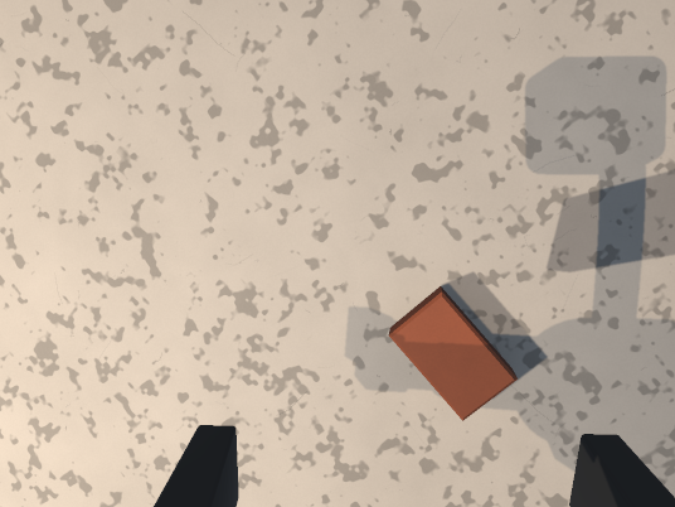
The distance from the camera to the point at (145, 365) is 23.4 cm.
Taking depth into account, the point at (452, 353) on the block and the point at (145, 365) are 12.6 cm apart.
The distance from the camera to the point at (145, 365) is 23.4 cm.
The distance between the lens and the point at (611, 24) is 19.7 cm.
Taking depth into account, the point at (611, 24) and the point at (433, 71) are 6.1 cm apart.
